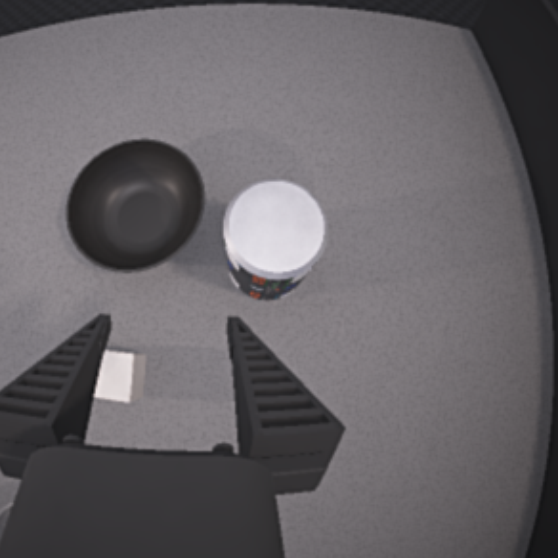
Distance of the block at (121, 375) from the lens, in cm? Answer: 28.4
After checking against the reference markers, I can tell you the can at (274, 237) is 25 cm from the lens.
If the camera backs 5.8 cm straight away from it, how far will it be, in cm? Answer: 30.8
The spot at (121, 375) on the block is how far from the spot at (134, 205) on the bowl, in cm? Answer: 17.3
